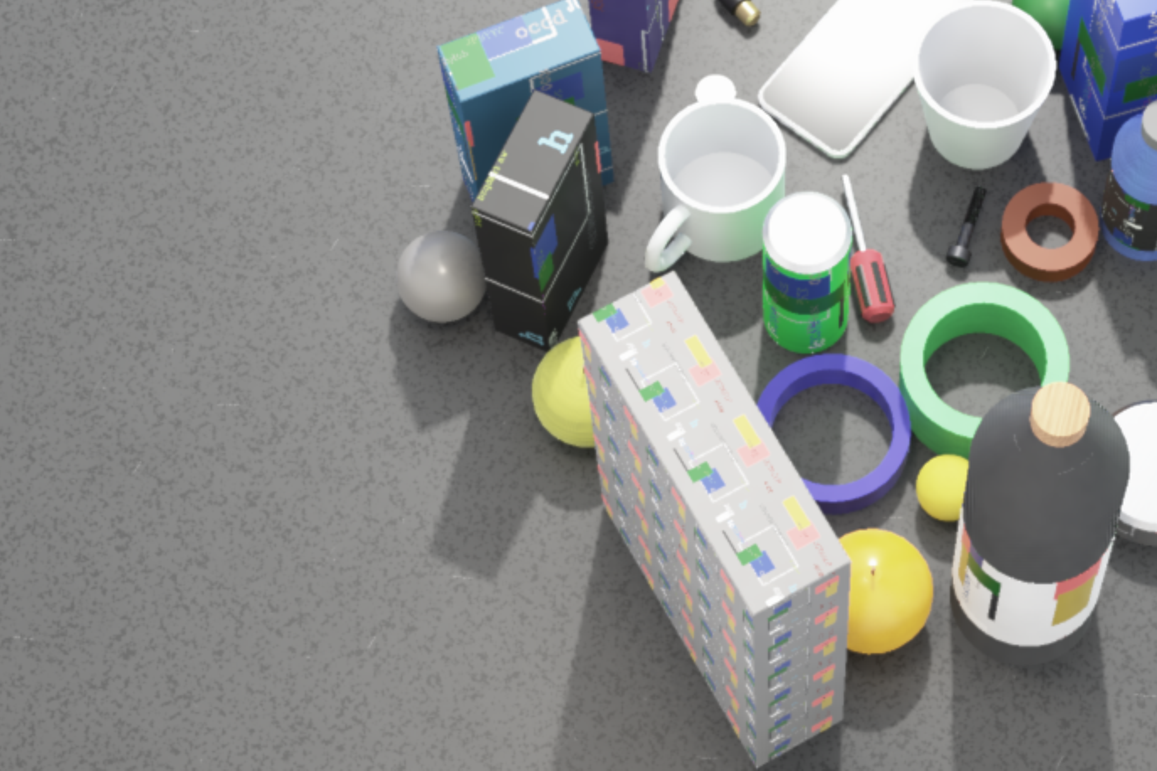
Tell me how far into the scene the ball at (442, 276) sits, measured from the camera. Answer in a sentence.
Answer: Its depth is about 206 cm.
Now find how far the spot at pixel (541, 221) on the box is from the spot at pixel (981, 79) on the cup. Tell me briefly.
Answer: About 36 cm, straight-line.
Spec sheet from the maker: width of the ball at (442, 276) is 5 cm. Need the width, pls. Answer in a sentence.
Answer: No need to estimate: it's 5 cm.
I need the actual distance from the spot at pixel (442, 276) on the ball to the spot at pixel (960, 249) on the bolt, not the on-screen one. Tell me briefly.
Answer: Straight line: 31 cm.
